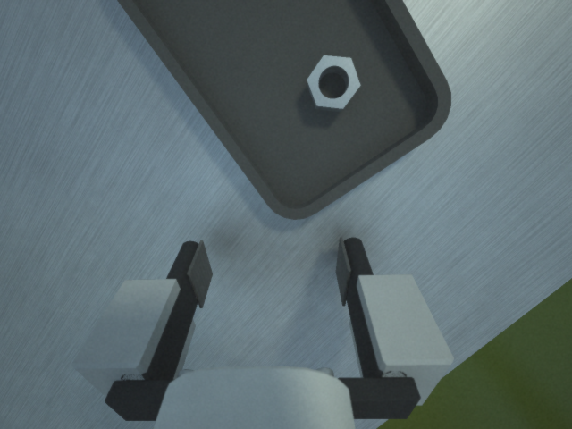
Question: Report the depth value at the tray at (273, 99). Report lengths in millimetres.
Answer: 121

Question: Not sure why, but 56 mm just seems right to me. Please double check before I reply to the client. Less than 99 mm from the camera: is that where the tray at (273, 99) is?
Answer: no

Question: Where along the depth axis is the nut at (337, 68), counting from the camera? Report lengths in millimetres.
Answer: 109

